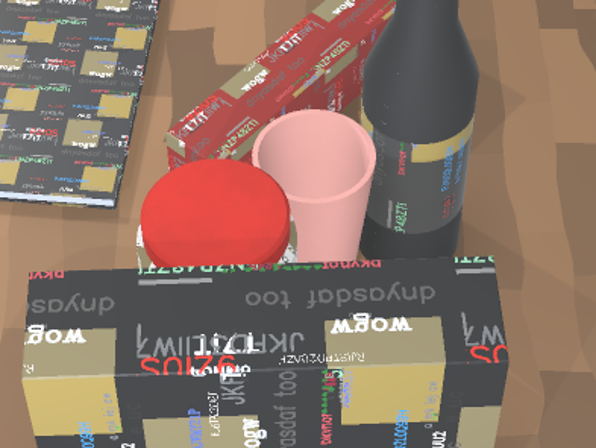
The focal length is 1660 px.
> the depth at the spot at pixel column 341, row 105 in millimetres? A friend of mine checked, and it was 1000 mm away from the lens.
1000
